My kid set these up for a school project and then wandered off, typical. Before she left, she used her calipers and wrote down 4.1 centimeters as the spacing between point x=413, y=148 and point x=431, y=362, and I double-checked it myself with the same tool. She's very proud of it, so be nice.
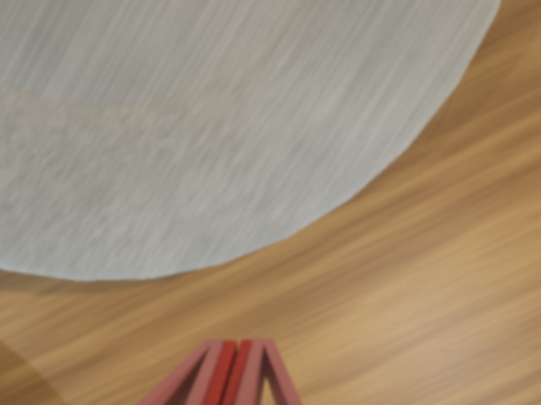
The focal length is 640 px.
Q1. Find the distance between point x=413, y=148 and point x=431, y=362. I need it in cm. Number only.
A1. 4.1

